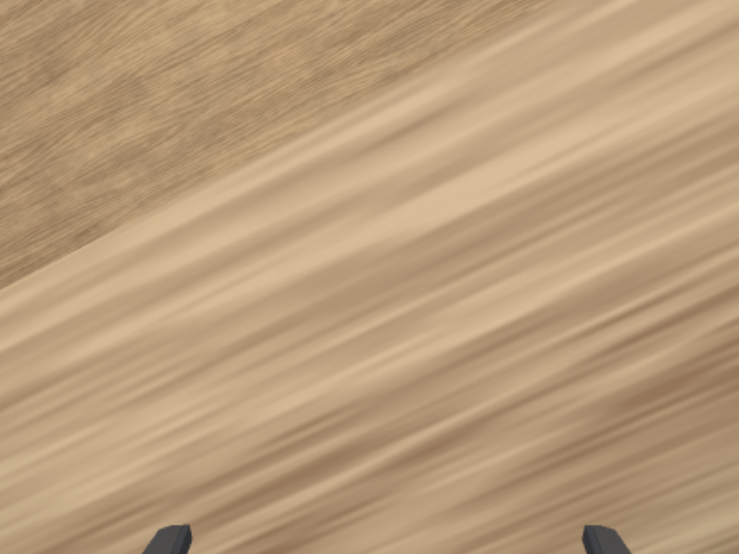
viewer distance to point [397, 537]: 0.145 meters
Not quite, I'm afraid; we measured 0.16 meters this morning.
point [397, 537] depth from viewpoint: 0.16 meters
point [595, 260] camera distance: 0.141 meters
